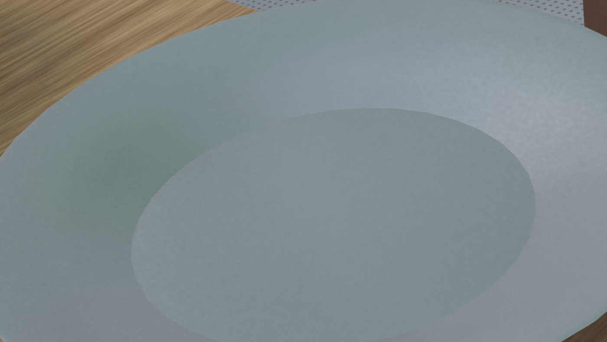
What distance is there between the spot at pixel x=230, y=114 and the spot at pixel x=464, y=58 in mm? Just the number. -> 80
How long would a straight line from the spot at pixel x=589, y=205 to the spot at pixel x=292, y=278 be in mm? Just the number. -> 87
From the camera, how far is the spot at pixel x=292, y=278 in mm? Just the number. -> 433
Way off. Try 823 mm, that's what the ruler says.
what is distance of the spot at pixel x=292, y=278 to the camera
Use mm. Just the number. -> 823
